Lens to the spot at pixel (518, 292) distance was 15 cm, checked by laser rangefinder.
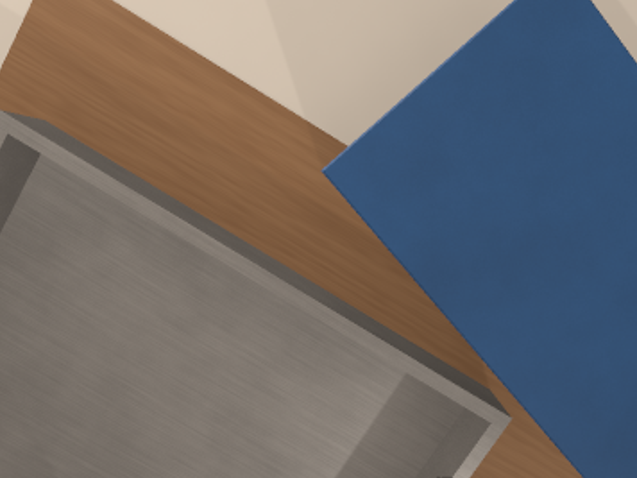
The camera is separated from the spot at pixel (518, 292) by 15 cm.
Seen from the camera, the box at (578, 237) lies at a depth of 14.8 cm.
